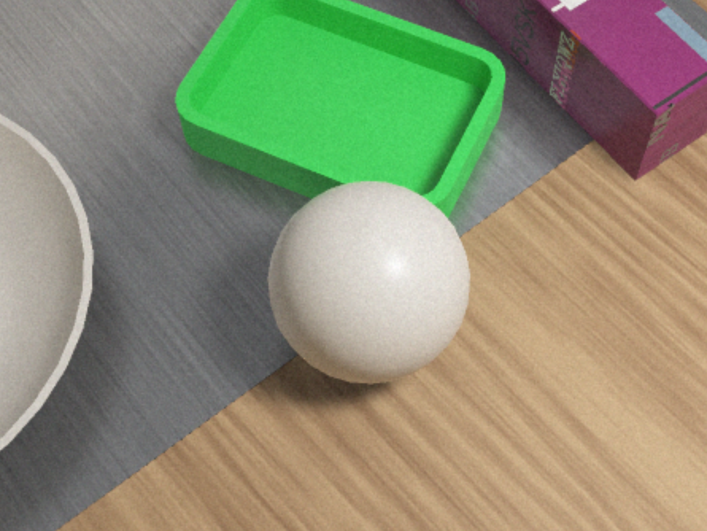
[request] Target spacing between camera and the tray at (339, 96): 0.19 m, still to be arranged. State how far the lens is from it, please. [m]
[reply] 0.476 m
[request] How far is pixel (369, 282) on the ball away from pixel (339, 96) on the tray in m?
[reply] 0.129 m
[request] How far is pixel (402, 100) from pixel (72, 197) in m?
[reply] 0.134 m
